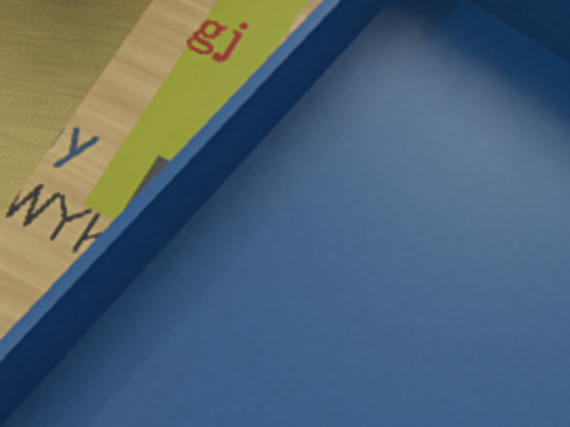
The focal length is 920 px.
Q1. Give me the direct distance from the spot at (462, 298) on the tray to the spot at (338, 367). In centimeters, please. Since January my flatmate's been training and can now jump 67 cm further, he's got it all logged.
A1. 3.2

